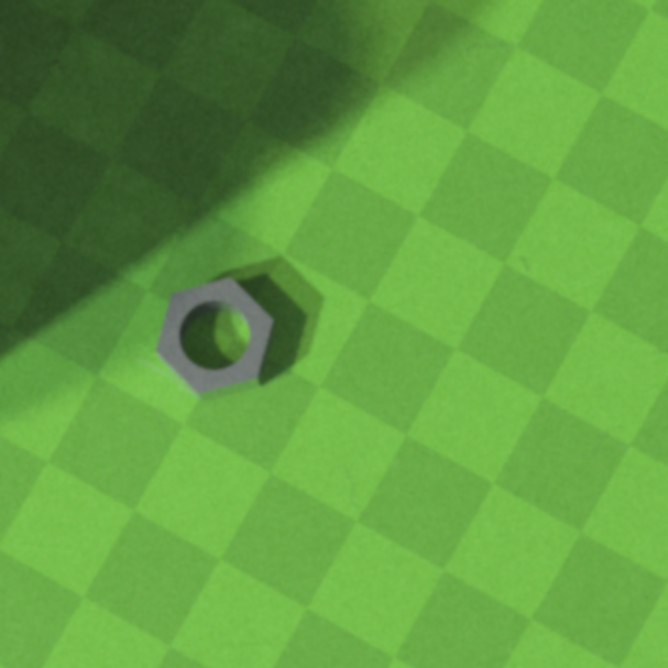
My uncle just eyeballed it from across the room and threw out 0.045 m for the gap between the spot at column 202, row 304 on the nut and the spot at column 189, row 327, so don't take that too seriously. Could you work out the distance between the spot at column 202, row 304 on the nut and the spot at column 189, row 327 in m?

~0.008 m

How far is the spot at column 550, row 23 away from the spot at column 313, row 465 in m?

~0.078 m

